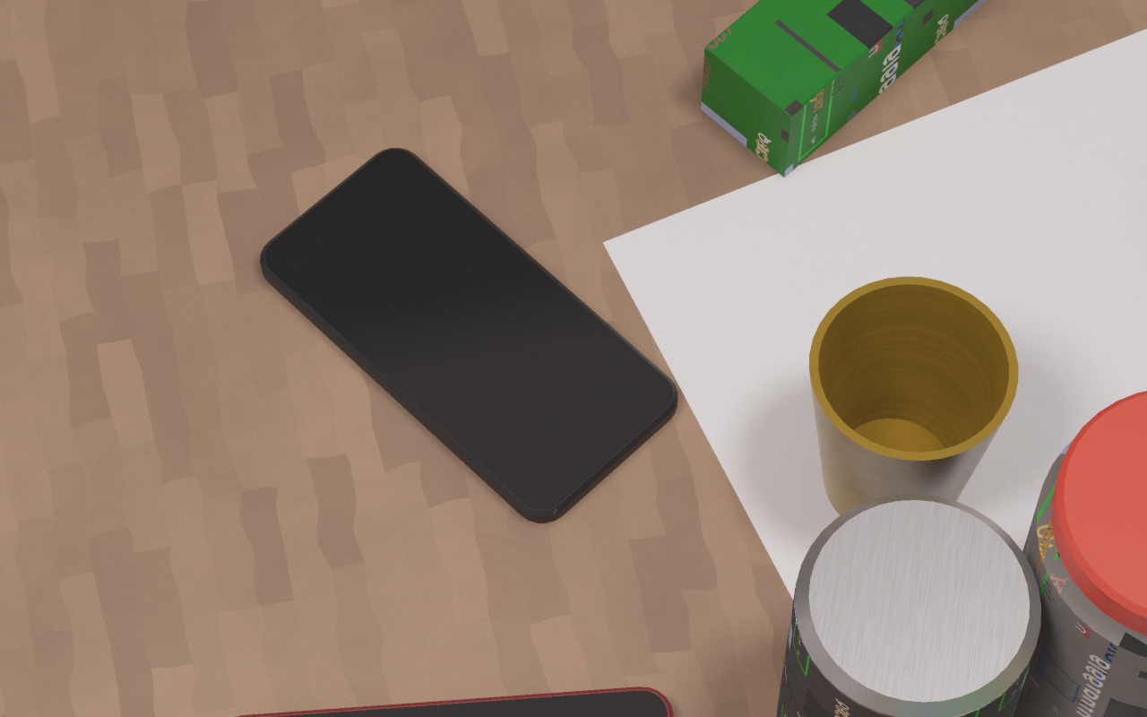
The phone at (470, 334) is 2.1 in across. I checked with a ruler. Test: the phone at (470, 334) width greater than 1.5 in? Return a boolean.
True

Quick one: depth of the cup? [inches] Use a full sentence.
The camera sees the cup at a depth of 30.1 in.

